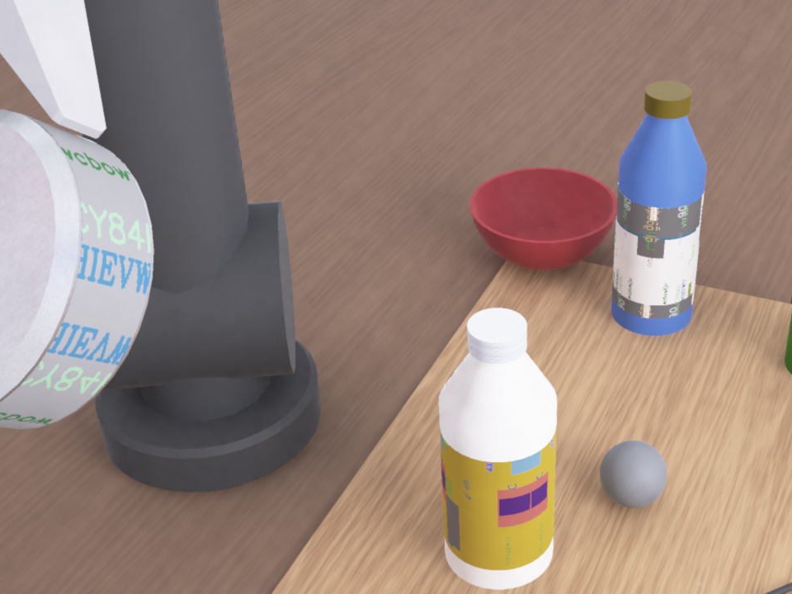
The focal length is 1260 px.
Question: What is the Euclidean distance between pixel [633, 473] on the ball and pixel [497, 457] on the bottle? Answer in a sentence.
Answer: The direct distance between pixel [633, 473] on the ball and pixel [497, 457] on the bottle works out to 0.116 m.

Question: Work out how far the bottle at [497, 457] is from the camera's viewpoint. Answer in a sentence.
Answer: Relative to the camera, the bottle at [497, 457] sits at a depth of 0.645 m.

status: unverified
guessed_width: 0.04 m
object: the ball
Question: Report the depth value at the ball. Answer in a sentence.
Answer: Relative to the camera, the ball sits at a depth of 0.728 m.

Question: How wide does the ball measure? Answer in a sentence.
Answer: The width across the ball works out to 0.039 m.

